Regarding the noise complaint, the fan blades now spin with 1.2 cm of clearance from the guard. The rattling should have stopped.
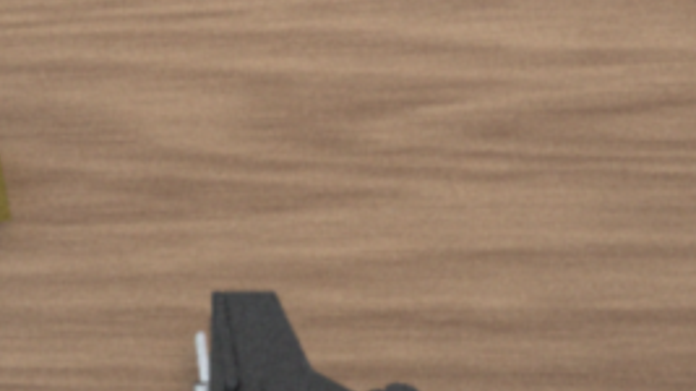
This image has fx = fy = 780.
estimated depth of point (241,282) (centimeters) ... 30
